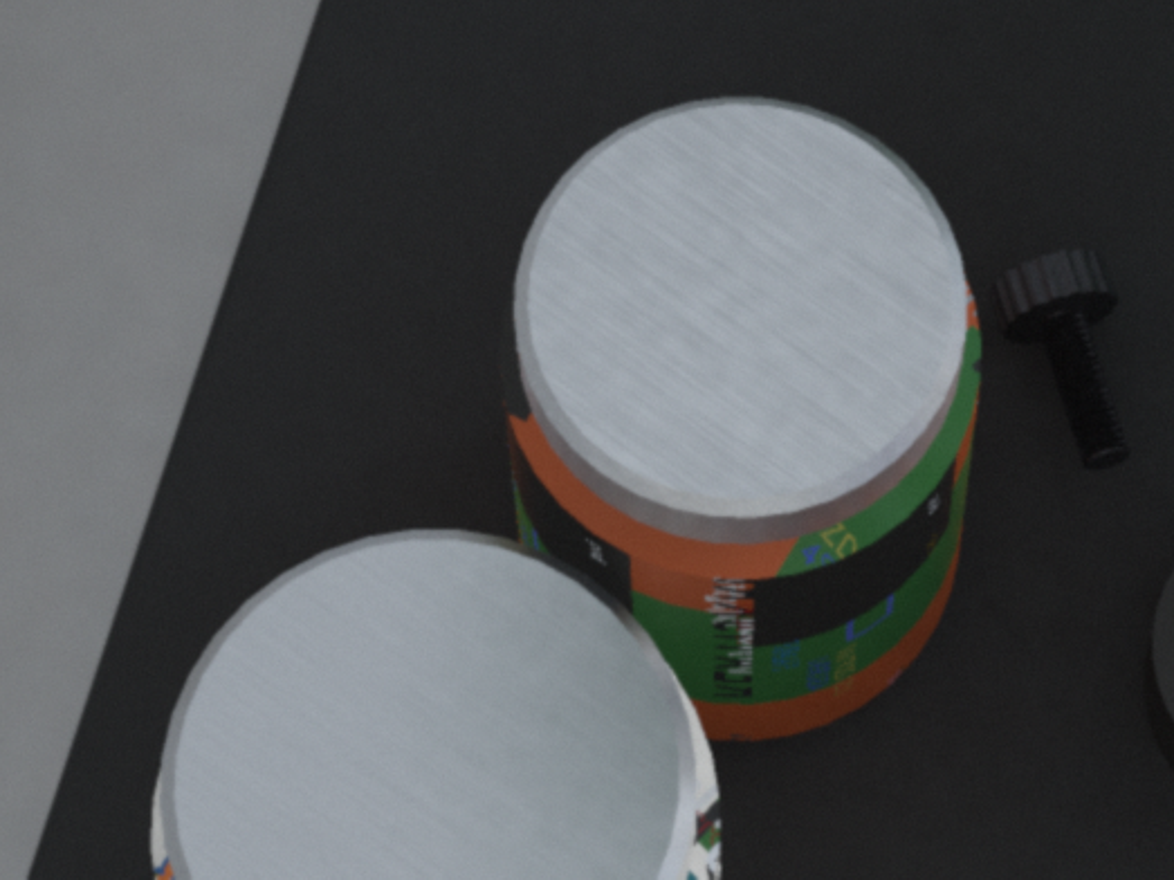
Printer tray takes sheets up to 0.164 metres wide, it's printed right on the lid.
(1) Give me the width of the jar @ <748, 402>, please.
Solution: approximately 0.066 metres
